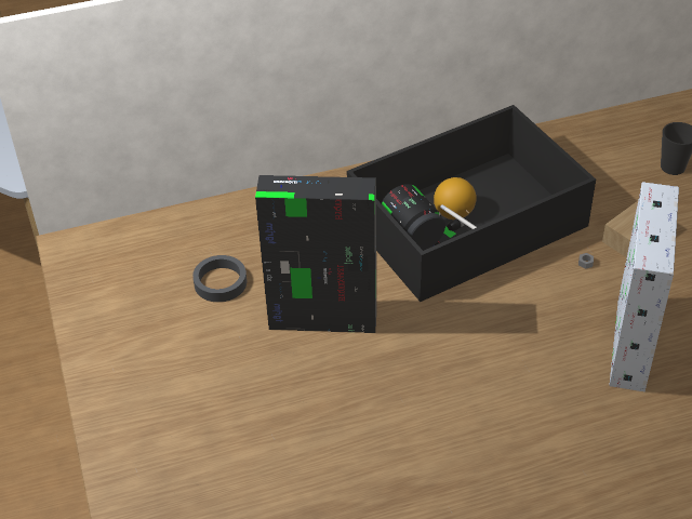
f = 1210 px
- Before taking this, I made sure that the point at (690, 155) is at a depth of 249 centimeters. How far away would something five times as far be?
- 1245 centimeters.
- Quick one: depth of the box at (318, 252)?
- 209 centimeters.
